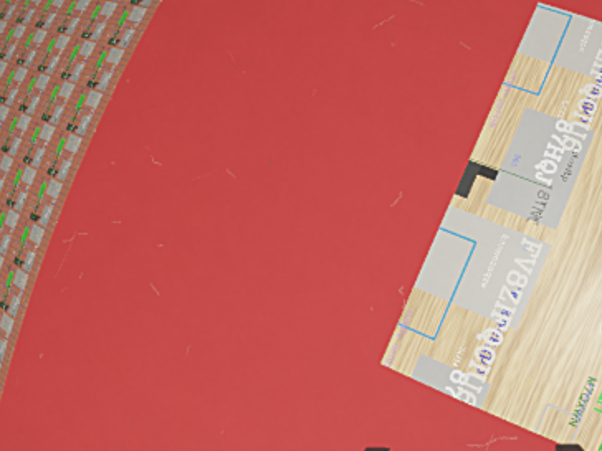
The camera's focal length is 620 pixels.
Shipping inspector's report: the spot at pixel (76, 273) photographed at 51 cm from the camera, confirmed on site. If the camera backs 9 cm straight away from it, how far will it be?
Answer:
60 cm.
